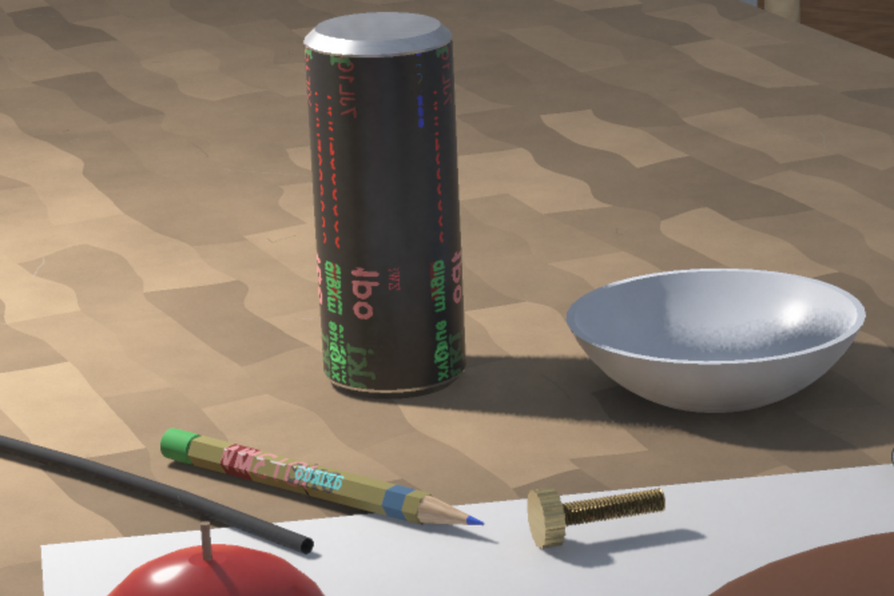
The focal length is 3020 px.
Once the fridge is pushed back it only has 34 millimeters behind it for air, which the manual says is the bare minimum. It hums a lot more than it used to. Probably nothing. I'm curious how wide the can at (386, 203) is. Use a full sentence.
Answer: The width across the can at (386, 203) works out to 52 millimeters.
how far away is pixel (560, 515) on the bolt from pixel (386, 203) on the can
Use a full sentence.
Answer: In the real scene, pixel (386, 203) on the can and pixel (560, 515) on the bolt are separated by 171 millimeters, point to point.
